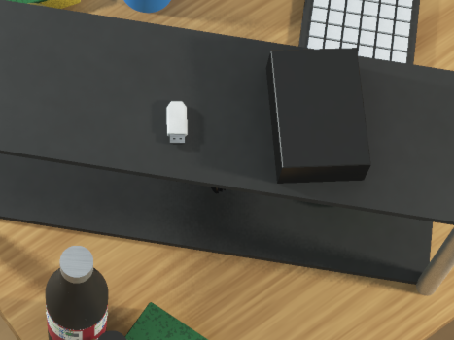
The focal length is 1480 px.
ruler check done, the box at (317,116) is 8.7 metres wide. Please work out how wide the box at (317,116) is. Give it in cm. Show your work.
8.7 metres can't be right, so I'll go by the picture.
Depth: about 138.2 cm
Edge pixels: (271, 119), (363, 110)
Size in pixels = sqrt((363 - 271)^2 + (119 - 110)^2) = 92 px
True size = depth * size in pixels / focal length = 138.2 * 92 / 1480 = 8.6 cm
